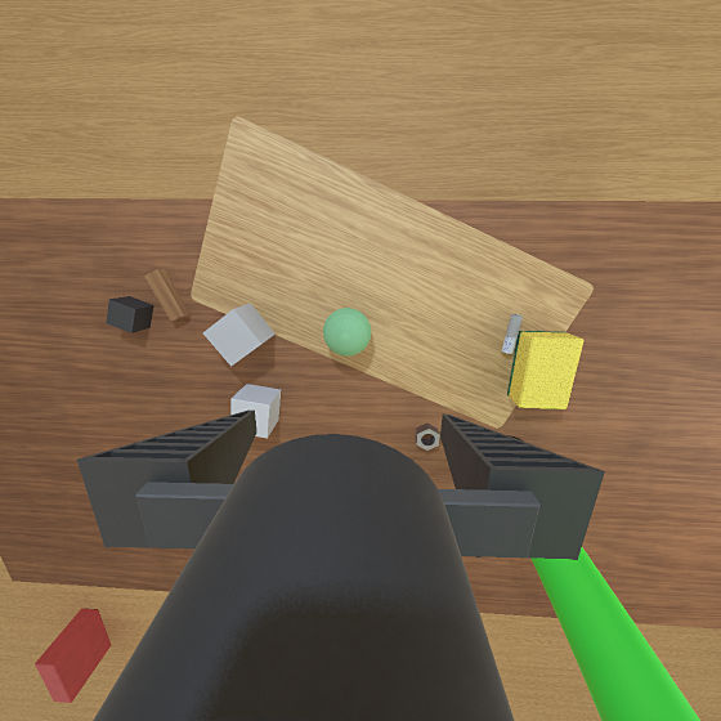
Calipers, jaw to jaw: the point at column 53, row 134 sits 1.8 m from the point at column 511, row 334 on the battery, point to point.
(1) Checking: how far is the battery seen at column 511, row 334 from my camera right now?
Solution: That's 0.422 m.
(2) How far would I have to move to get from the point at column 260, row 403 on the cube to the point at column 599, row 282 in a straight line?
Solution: Straight line: 0.491 m.
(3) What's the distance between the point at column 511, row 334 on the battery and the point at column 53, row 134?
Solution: It's 1.8 m.
